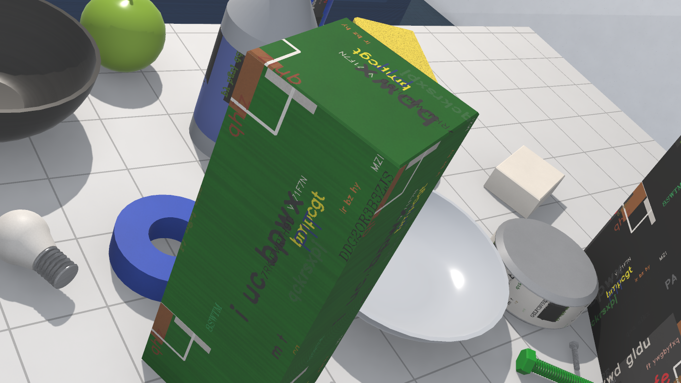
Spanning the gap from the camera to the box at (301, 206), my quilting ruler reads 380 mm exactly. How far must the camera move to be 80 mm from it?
300 mm.

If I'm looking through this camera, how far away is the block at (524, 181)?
823 mm.

